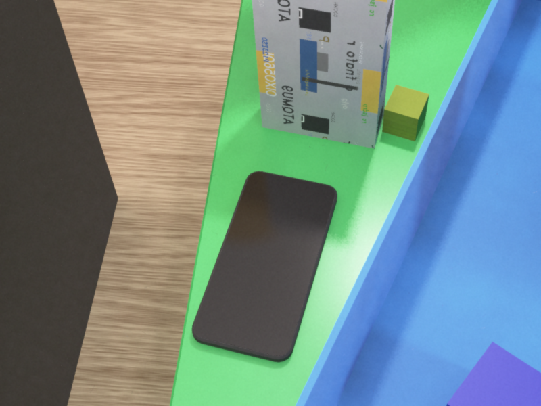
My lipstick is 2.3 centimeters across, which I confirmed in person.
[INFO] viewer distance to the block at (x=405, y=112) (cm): 72
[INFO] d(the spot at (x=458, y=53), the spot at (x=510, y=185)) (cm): 15
